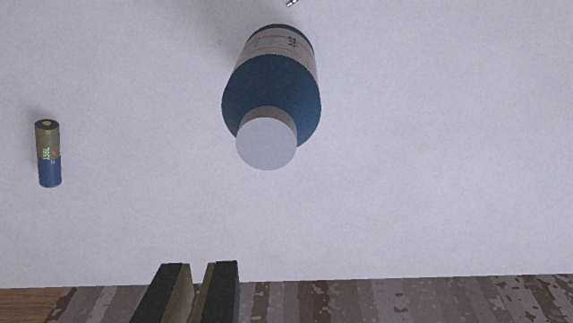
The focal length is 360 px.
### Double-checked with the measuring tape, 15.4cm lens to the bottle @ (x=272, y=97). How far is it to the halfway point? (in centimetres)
7.7

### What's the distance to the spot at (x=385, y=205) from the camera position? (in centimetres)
30.3

